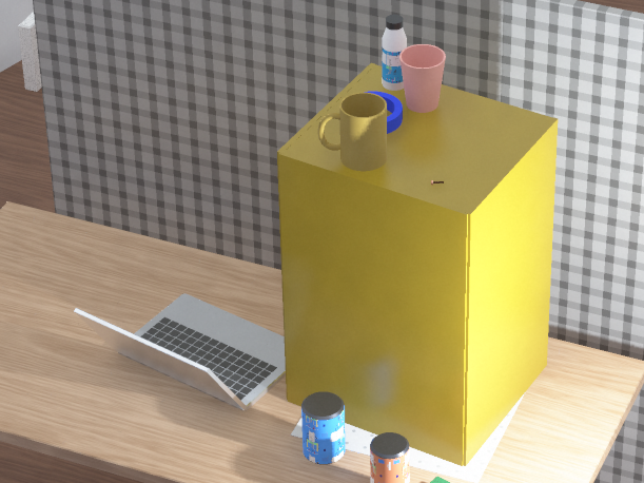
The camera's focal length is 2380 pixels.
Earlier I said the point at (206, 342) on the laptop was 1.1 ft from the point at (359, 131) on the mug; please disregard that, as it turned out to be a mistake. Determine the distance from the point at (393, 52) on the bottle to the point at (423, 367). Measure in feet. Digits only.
1.8
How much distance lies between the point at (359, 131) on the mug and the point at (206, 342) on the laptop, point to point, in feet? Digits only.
2.3
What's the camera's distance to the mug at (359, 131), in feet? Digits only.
12.7
